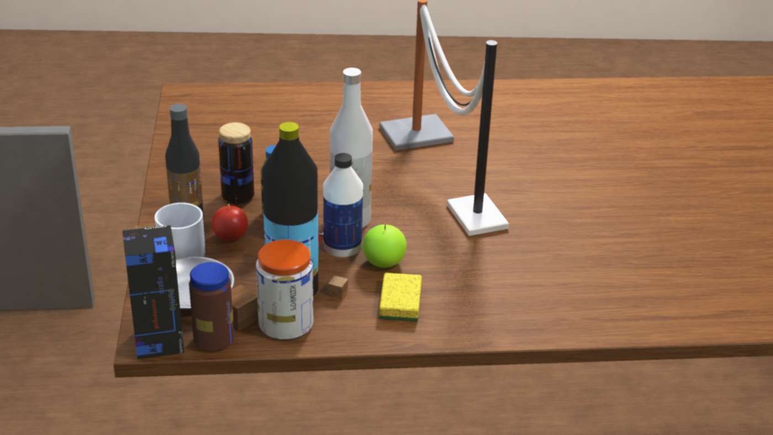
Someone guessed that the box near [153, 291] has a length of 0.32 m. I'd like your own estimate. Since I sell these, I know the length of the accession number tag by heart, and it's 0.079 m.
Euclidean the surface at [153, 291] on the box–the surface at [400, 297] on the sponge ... 0.41 m
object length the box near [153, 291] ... 0.21 m
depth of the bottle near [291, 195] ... 1.82 m
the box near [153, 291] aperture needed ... 0.07 m
